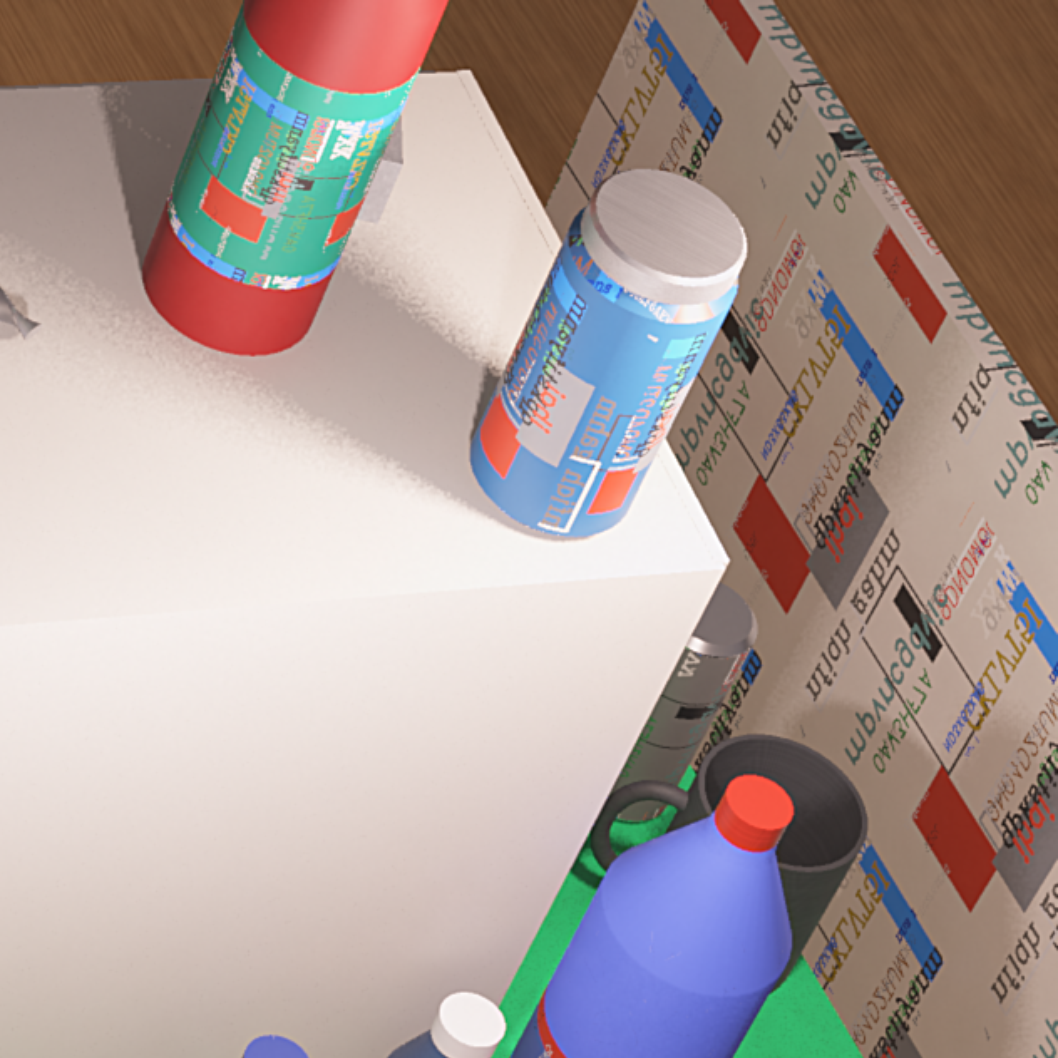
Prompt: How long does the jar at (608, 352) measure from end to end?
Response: 0.16 metres

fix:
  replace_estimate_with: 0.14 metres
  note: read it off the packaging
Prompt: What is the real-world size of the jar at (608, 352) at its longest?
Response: 0.14 metres

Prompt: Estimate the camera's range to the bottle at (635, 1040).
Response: 2.16 metres

